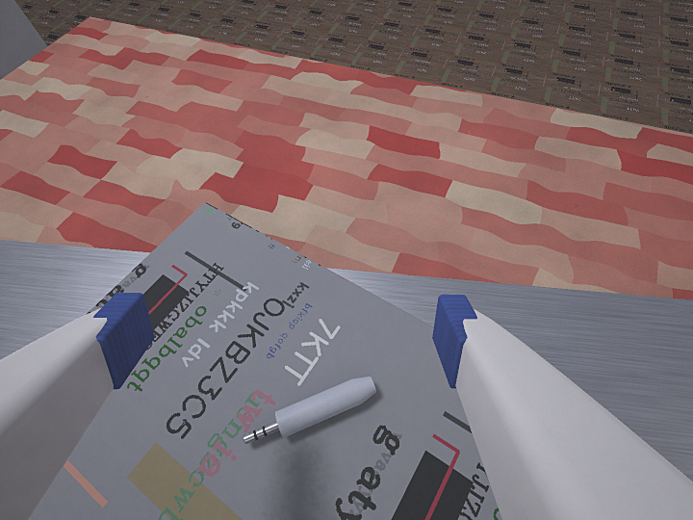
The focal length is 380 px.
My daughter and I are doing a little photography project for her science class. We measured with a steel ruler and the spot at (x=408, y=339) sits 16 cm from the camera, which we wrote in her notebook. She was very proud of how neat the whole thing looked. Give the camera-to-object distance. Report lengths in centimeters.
16 cm
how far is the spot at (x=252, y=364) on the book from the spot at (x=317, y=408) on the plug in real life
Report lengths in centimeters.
About 3.6 cm
